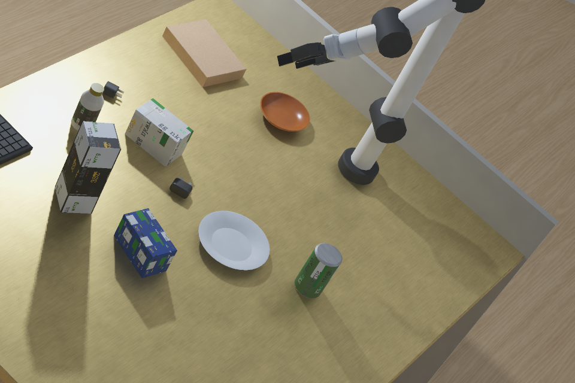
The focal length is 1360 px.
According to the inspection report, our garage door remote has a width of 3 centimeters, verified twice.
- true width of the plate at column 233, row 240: 17 centimeters
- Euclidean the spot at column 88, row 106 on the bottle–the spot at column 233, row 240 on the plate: 44 centimeters
